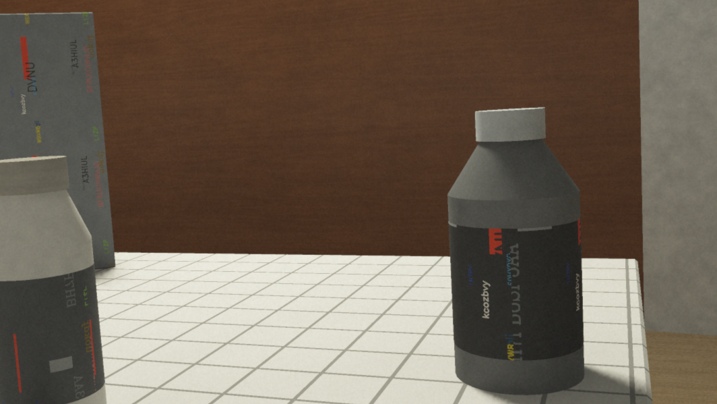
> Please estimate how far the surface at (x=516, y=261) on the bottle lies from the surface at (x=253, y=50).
688 millimeters
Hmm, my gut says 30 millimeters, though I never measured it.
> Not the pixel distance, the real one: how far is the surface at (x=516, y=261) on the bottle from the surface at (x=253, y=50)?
688 millimeters
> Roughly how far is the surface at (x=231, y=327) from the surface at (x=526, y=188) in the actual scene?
210 millimeters
